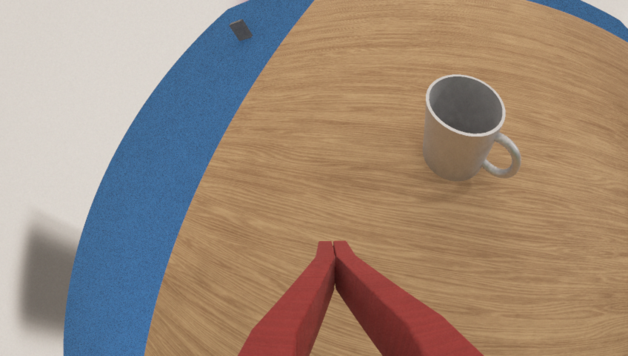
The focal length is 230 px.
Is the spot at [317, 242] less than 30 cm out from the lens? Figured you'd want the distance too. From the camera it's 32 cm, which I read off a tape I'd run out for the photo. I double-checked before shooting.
No
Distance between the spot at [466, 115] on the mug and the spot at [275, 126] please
About 35 cm
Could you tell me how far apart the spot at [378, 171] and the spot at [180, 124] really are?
About 326 cm
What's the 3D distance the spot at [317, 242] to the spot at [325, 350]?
About 15 cm
